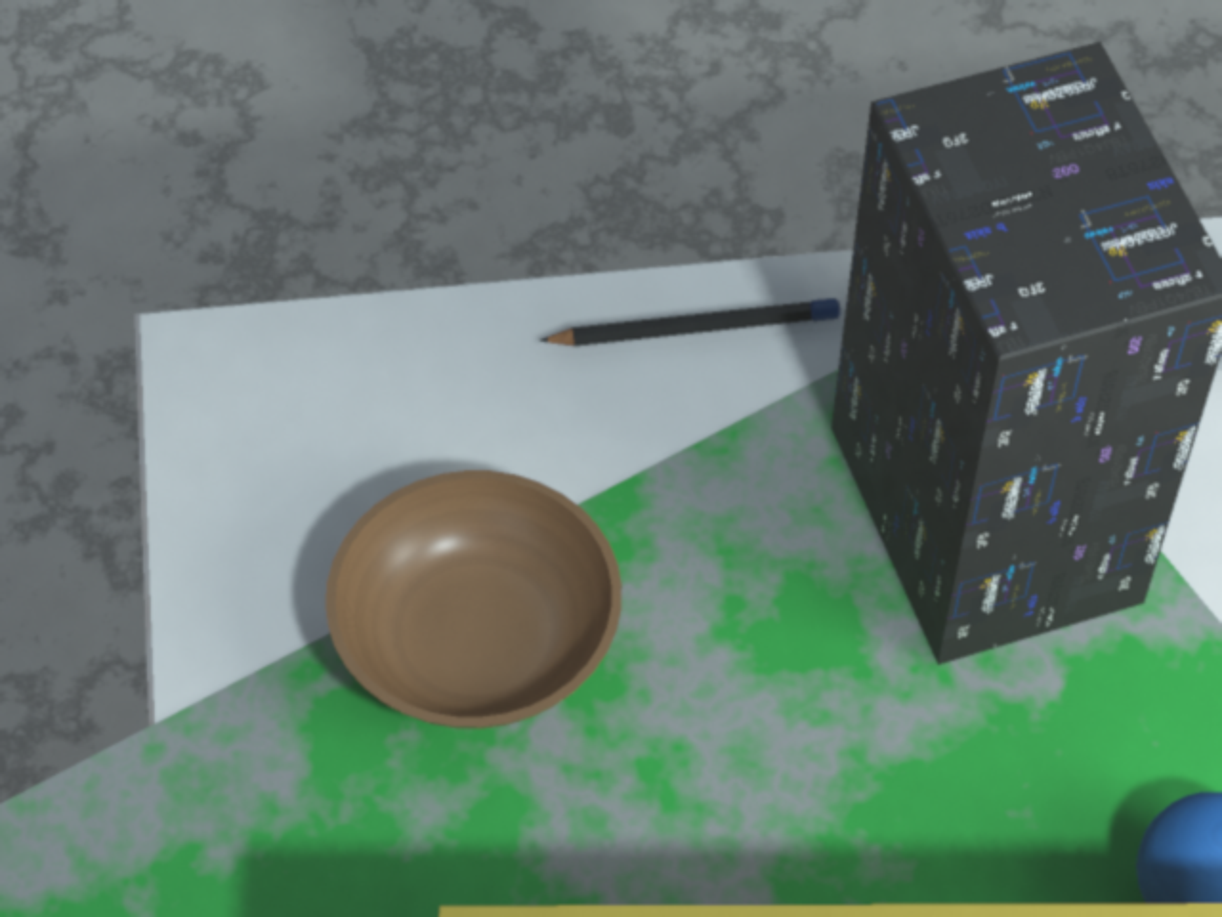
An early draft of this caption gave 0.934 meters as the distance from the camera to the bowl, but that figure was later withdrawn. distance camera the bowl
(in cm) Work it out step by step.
True span ~ 8.4 cm
Endpoints: (376, 694), (569, 501)
Apparent span = sqrt((569 - 376)**2 + (694 - 501)**2) = 273 px
Focal length ~ 2980 px
Depth = focal length * true span / apparent span = 2980 * 8.4 / 273 = 91.7 cm
